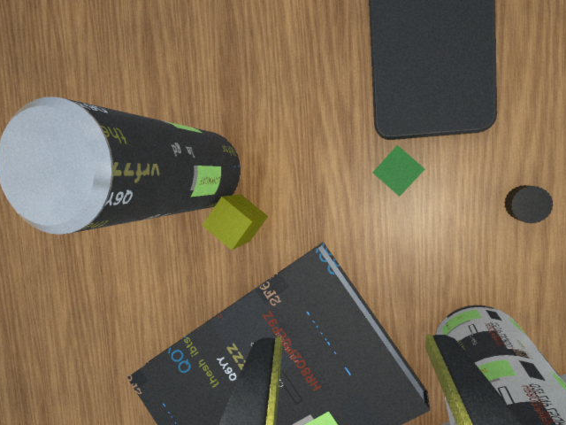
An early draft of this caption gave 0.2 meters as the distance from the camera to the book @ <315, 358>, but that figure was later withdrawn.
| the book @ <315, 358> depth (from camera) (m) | 0.248 |
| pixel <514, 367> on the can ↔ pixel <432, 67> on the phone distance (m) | 0.164 |
